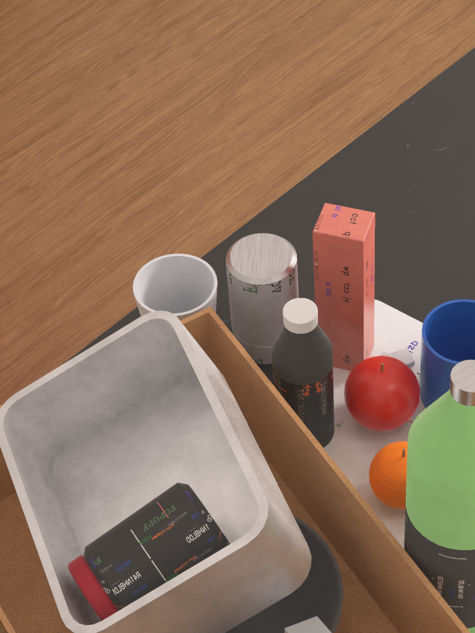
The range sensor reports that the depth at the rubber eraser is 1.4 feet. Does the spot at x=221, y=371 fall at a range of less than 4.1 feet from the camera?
no

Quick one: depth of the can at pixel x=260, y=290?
about 5 feet

